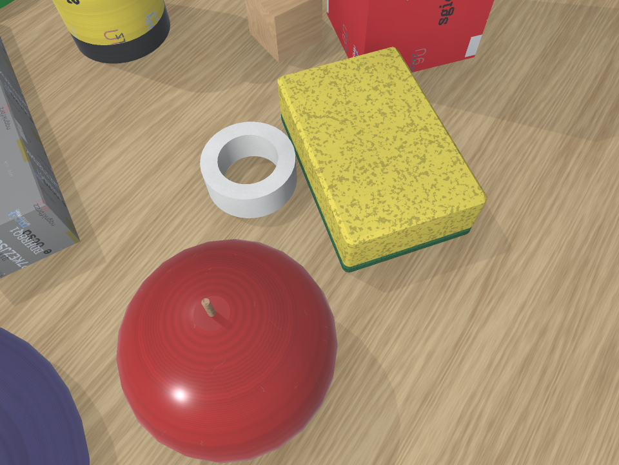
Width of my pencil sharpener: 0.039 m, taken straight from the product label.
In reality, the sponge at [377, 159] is 0.074 m wide.
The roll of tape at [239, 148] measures 0.049 m across.
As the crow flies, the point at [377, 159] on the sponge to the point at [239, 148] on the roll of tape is 0.081 m.
